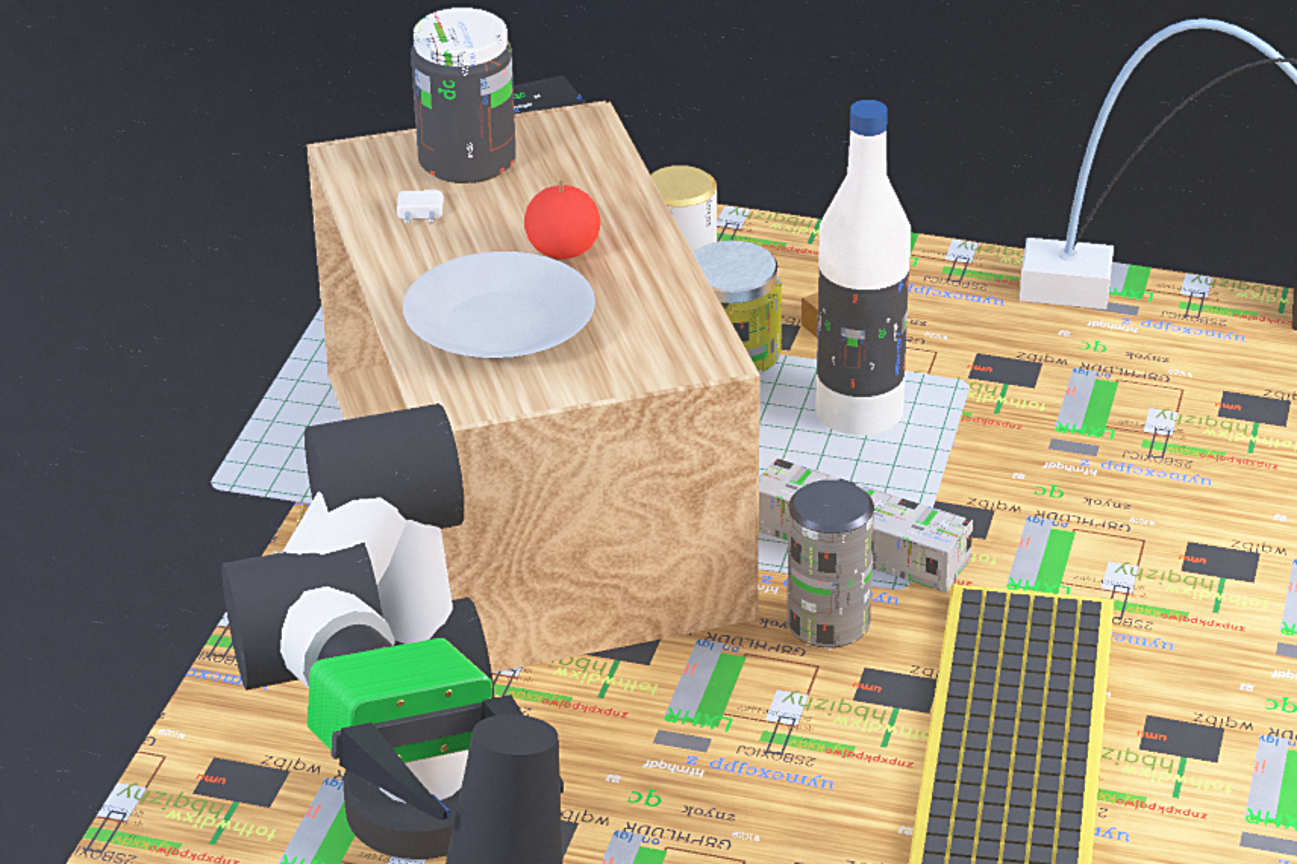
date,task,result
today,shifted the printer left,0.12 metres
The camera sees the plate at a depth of 2.37 metres.
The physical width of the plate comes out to 0.14 metres.
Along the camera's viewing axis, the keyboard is 2.3 metres out.
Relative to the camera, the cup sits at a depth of 1.86 metres.
